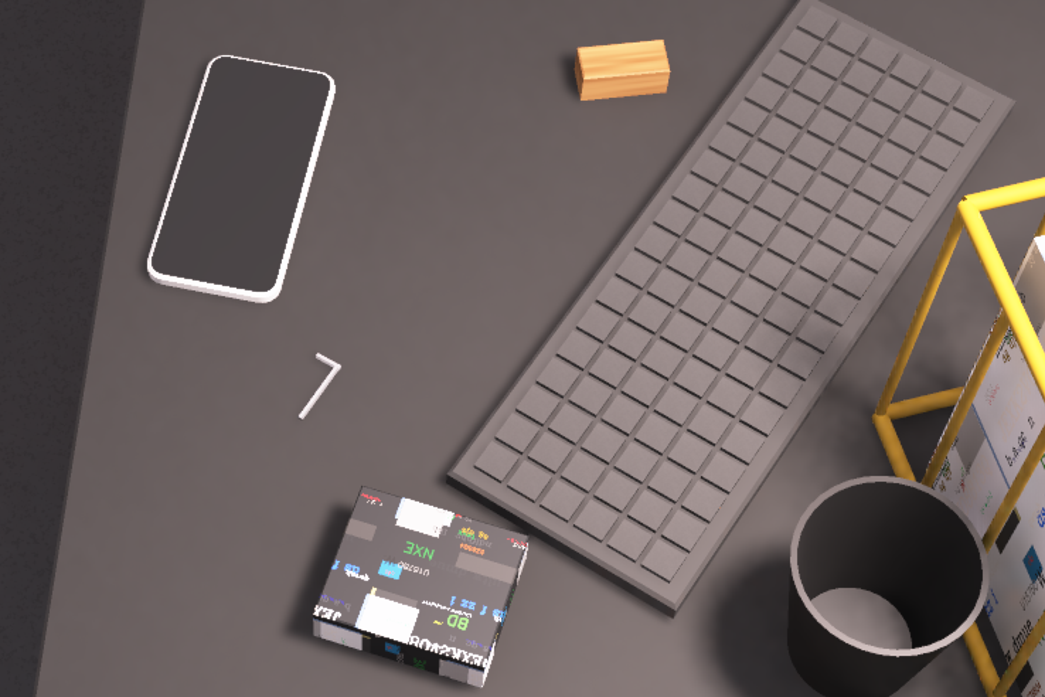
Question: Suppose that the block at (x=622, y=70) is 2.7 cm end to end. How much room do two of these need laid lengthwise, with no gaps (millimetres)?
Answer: 54

